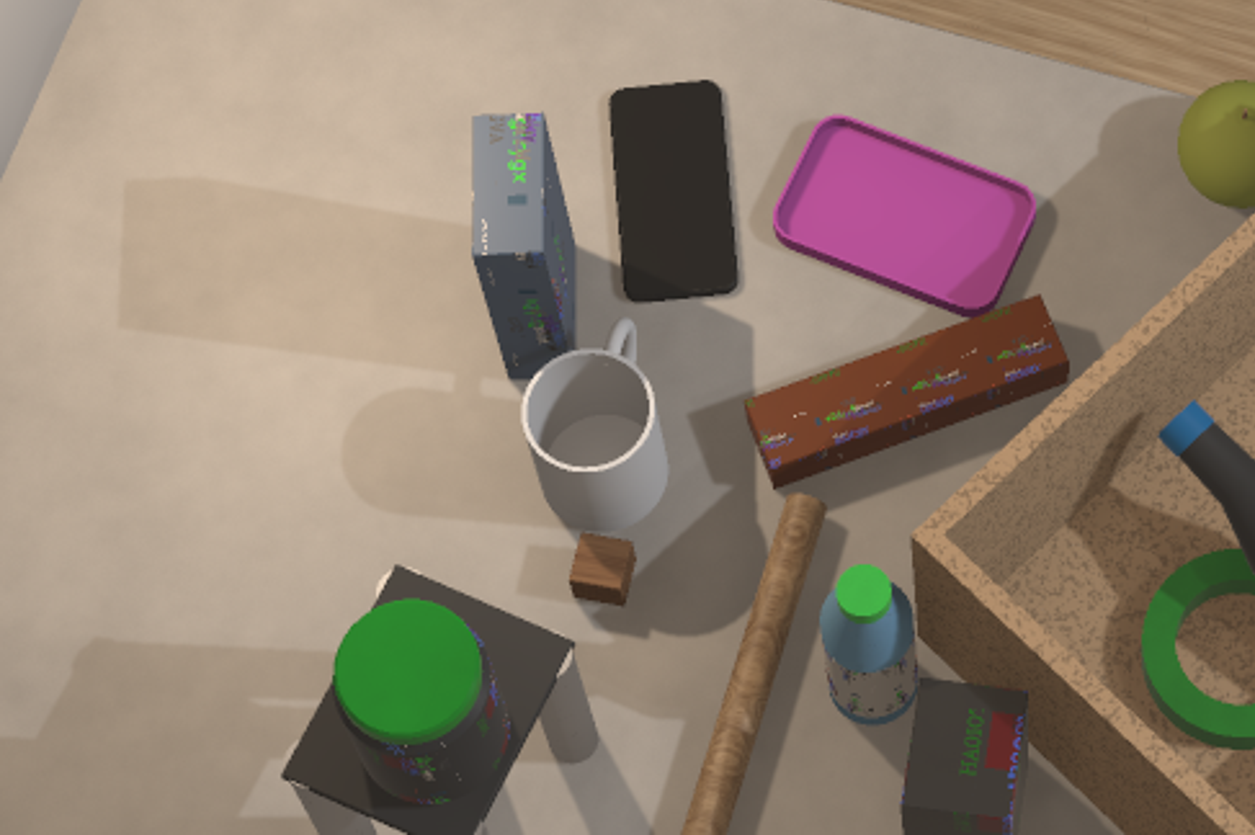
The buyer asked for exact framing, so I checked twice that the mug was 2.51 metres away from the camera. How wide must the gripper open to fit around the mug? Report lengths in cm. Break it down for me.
Distance from the camera ≈ 251.0 cm (from the question)
Endpoints: (528, 448), (655, 414)
Size in the image = √((655 - 528)² + (448 - 414)²) = 131 px
Focal length ≈ 4100 px
True size = distance from the camera · size in the image / focal length = 251.0 · 131 / 4100 = 8.0 cm
